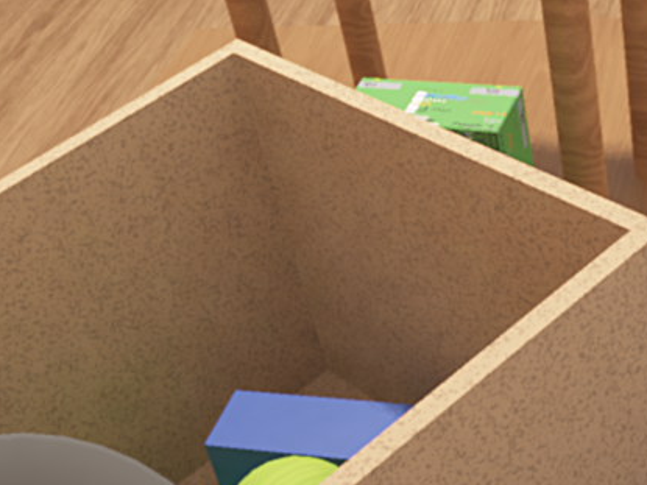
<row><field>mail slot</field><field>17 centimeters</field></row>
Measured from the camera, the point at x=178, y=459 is 70 centimeters away.
